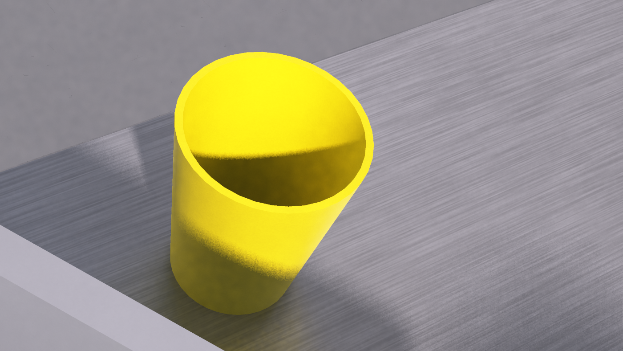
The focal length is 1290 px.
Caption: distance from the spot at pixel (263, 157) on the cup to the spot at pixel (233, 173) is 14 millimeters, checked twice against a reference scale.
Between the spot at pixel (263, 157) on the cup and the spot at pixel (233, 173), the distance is 14 millimeters.
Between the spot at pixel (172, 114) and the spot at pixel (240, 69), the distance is 88 millimeters.
